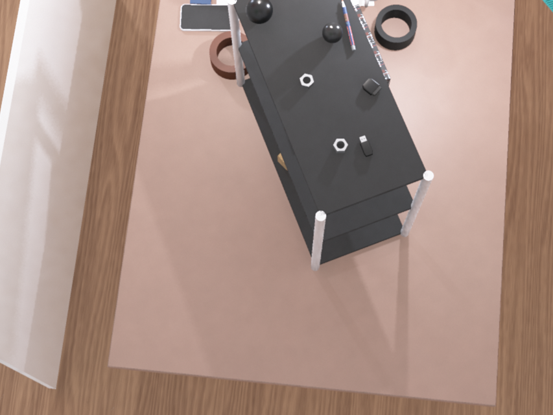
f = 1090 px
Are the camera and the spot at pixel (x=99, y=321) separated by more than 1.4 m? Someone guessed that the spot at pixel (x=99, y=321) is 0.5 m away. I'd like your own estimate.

Yes.

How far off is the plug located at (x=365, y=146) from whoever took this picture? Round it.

Approx. 2.2 m.

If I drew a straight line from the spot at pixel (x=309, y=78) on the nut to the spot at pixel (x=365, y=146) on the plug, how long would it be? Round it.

Approx. 0.2 m.

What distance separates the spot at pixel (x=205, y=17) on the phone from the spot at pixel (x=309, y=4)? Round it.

Approx. 0.6 m.

